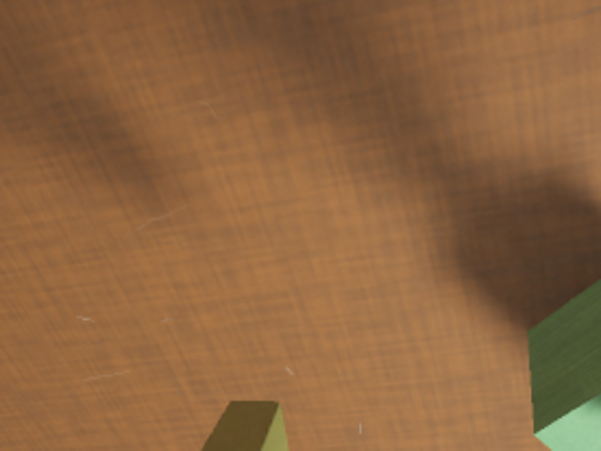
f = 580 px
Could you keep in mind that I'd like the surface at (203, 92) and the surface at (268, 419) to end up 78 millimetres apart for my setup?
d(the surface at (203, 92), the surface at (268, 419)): 79 millimetres
